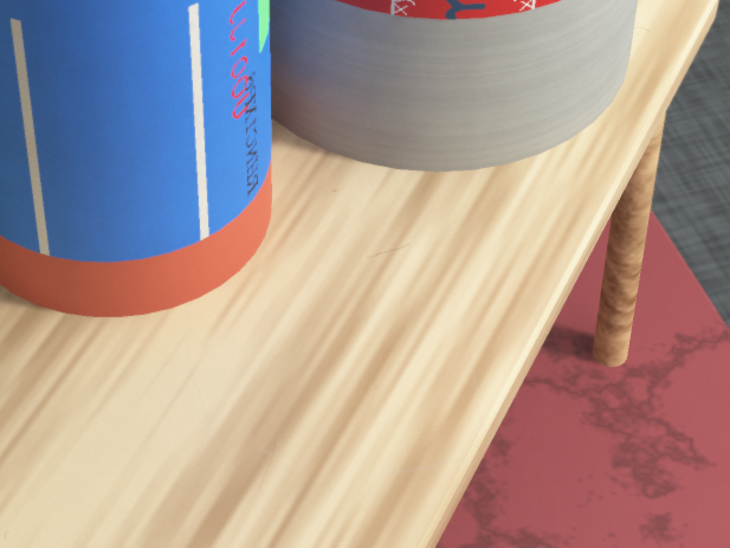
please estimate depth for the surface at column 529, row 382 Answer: Its depth is about 21.9 in.
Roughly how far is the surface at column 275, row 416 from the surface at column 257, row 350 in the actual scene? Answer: Somewhere around 0.6 in.
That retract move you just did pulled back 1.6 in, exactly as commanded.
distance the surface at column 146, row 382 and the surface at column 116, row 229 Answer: That's roughly 1.1 in.
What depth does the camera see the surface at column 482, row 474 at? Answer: The depth is 21 in.
